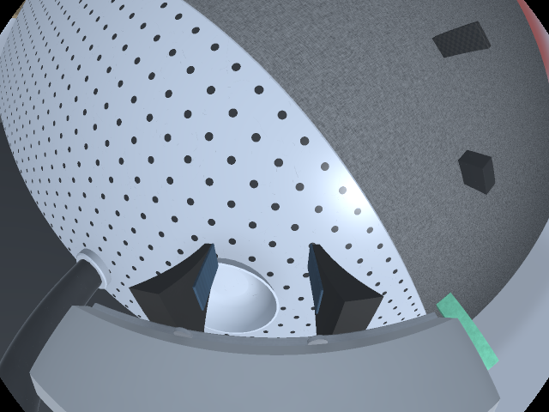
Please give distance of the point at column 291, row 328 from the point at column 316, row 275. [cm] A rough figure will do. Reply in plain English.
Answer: The vector from the point at column 291, row 328 to the point at column 316, row 275 has a length of 33 cm.
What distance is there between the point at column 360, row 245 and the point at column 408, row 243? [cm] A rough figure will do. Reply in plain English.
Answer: The Euclidean distance from the point at column 360, row 245 to the point at column 408, row 243 measures 132 cm.
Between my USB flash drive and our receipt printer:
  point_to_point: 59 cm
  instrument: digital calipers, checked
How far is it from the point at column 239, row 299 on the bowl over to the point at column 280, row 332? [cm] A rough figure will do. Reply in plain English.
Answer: The direct distance between the point at column 239, row 299 on the bowl and the point at column 280, row 332 works out to 13 cm.
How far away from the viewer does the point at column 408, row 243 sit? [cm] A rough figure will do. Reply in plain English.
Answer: The point at column 408, row 243 sits 123 cm from the camera.
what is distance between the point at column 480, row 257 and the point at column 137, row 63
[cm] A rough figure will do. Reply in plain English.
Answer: Going straight from the point at column 480, row 257 to the point at column 137, row 63 covers 290 cm.
